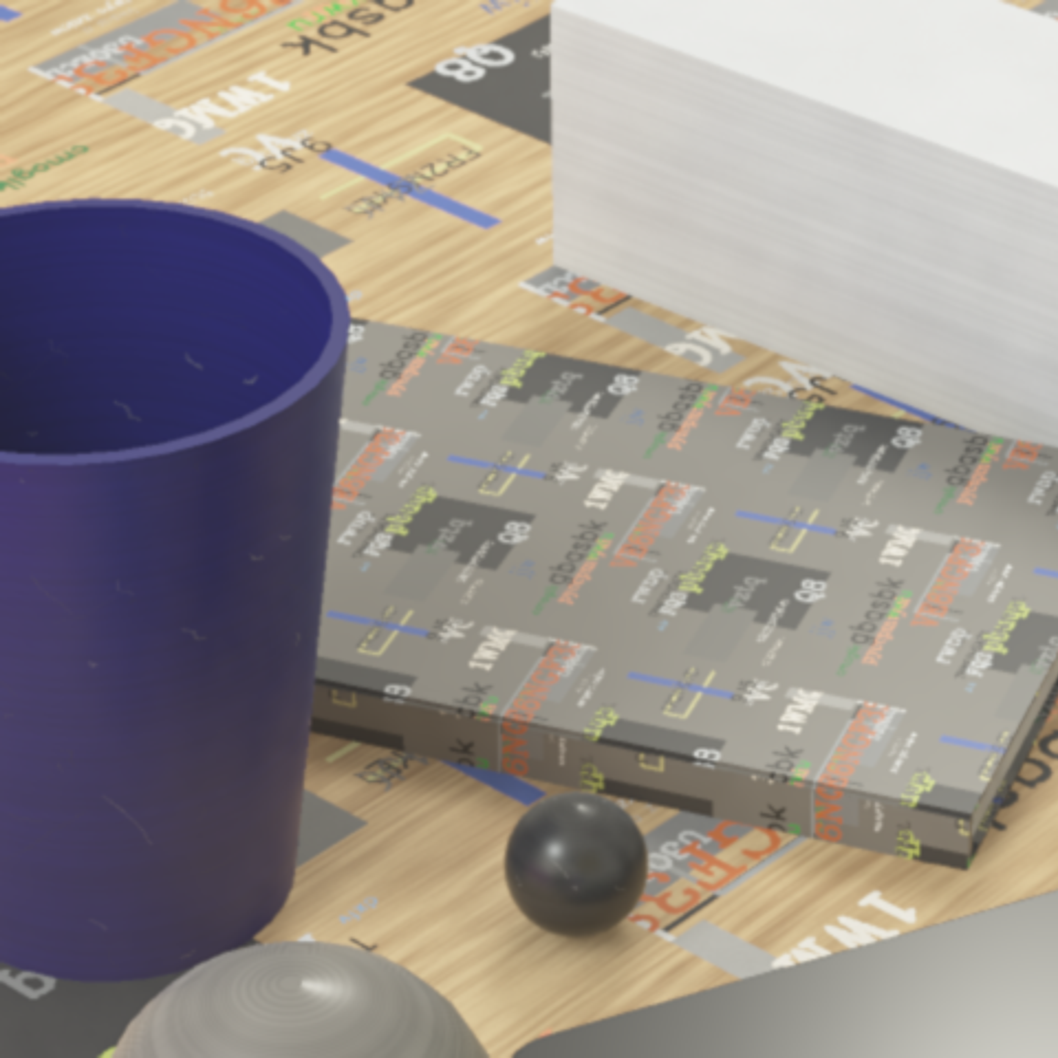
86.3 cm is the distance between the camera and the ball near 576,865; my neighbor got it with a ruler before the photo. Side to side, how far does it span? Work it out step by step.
Depth ≈ 86.3 cm, as given
Endpoints: (503, 864), (649, 864)
Apparent size = 649 - 503 = 146 px
Focal length ≈ 4900 px
Actual size = depth × apparent size / focal length = 86.3 × 146 / 4900 = 2.6 cm
